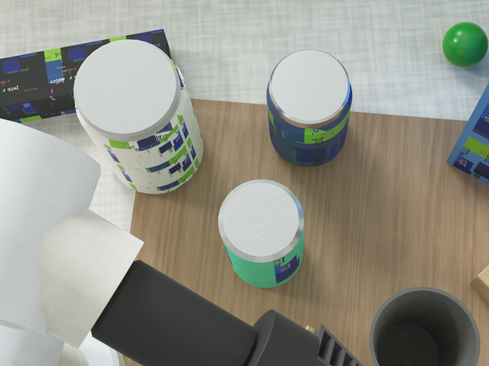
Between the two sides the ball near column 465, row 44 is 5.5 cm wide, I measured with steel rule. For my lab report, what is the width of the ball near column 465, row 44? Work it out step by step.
Physical size = 5.5 cm (your figure)
No estimate is needed, so the answer is 5.5 cm.
